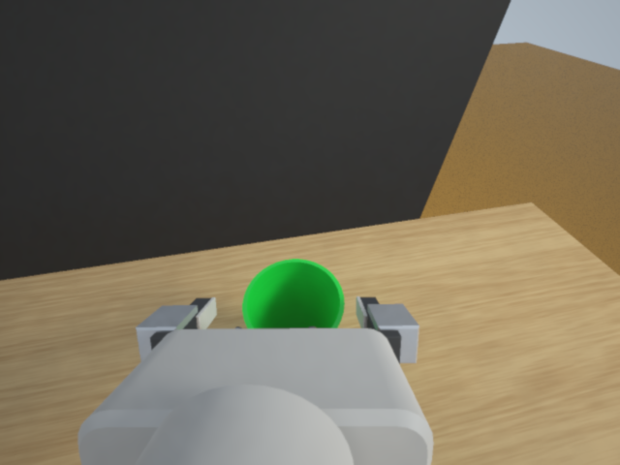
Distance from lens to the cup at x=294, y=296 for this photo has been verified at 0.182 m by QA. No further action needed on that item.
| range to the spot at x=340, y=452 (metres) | 0.05 |
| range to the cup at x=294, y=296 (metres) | 0.182 |
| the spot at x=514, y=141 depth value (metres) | 1.633 |
